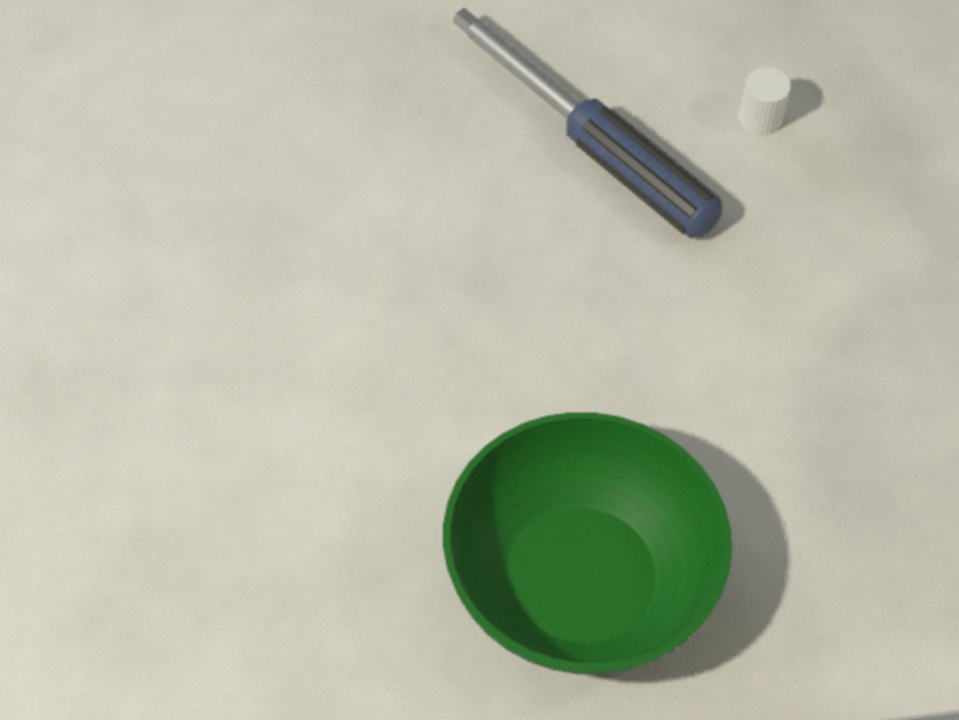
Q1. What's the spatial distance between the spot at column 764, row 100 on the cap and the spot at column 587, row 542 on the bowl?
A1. 219mm

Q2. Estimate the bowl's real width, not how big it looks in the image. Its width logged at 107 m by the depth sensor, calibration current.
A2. 107 m can't be right. It looks like about 107mm.

